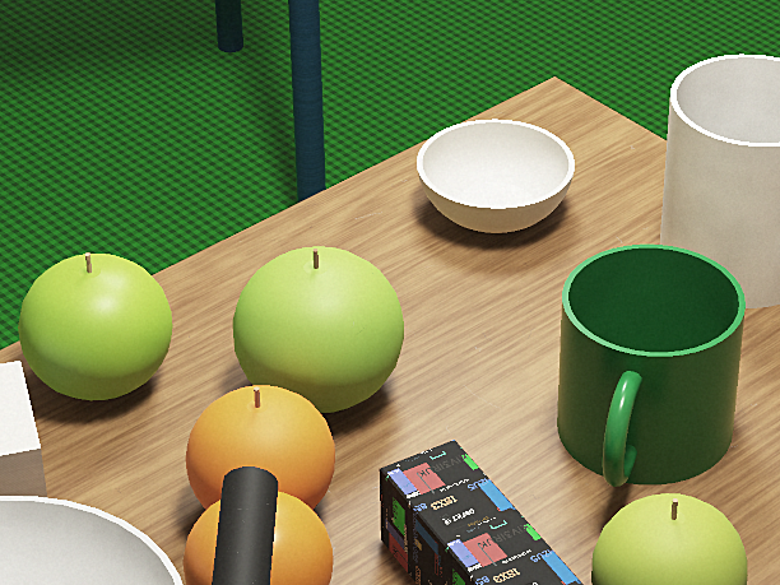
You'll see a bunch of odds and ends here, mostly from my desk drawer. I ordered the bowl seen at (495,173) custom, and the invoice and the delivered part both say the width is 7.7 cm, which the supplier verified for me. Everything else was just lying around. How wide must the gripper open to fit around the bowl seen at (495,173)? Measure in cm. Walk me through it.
True span = 7.7 cm (as stated)
No estimate is needed, so the answer is 7.7 cm.
